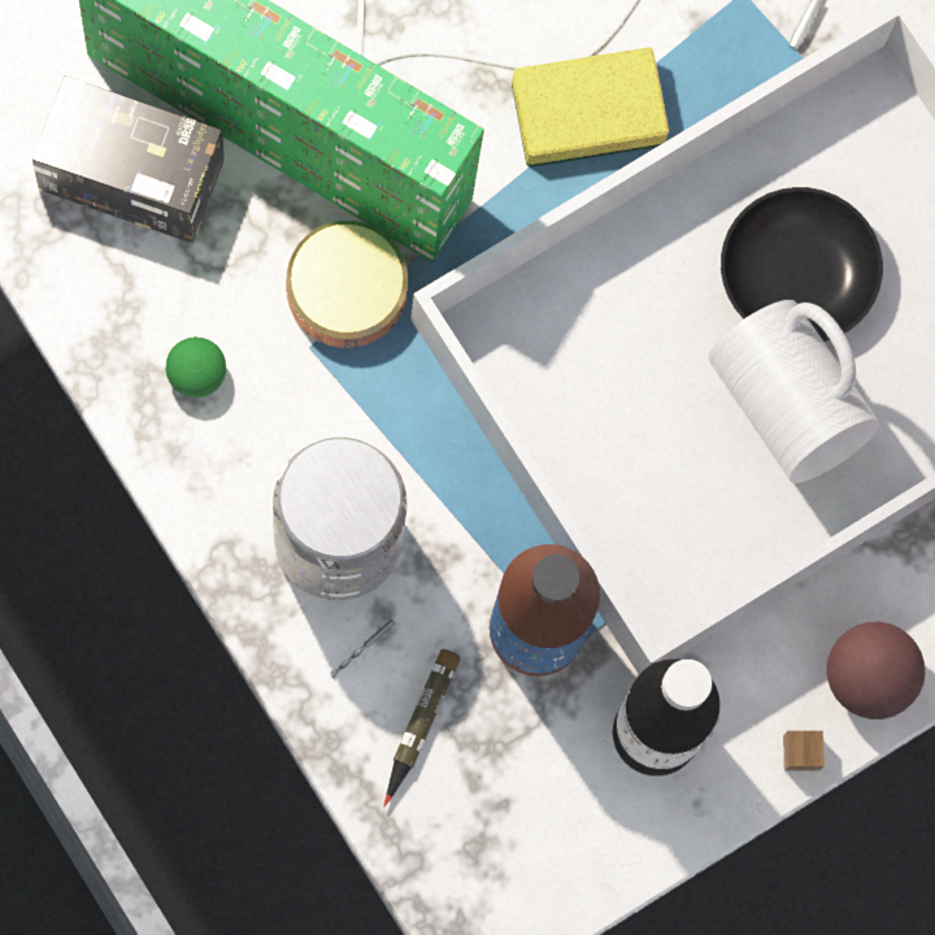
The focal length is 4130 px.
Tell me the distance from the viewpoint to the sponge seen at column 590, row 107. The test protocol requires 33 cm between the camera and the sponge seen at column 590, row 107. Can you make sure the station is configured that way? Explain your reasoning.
Actual size ≈ 7.1 cm
Edge pixels: (582, 57), (597, 156)
Size in pixels = √((597 - 582)² + (156 - 57)²) = 100 px
Depth = focal length · actual size / size in pixels = 4130 · 7.1 / 100 = 293.2 cm
